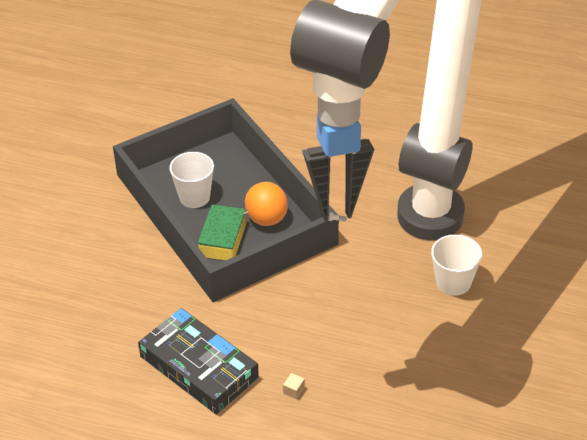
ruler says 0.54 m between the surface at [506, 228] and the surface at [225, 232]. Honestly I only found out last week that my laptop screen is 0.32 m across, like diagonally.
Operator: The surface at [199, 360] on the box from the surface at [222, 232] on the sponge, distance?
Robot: roughly 0.3 m
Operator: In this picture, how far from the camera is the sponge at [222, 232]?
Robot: roughly 2.41 m
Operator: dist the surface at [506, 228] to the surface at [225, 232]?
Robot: 0.54 m
